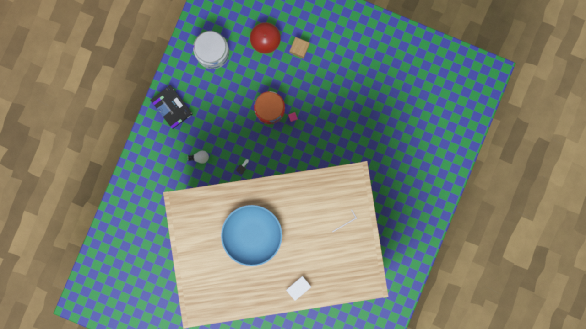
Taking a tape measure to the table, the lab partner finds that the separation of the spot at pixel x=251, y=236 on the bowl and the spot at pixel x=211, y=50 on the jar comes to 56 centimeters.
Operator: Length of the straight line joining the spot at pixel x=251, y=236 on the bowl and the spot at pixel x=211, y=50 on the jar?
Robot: 56 centimeters
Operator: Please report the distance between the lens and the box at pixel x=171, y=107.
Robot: 259 centimeters
